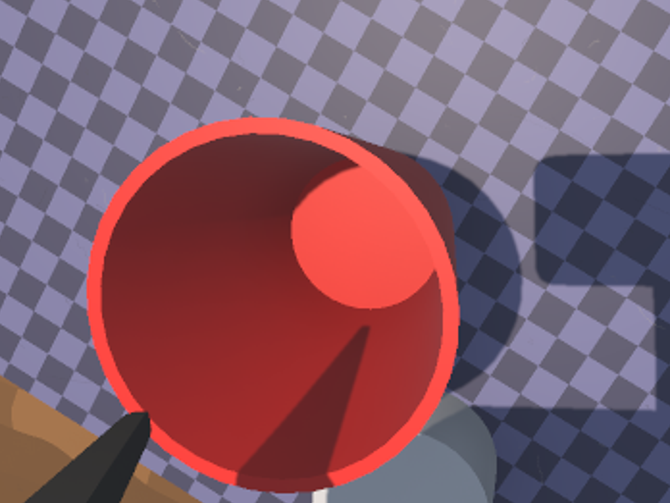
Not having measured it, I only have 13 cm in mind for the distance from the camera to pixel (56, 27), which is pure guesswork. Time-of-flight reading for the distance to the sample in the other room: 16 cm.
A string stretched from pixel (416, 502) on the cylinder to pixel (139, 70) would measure 15 cm.
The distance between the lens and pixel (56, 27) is 26 cm.
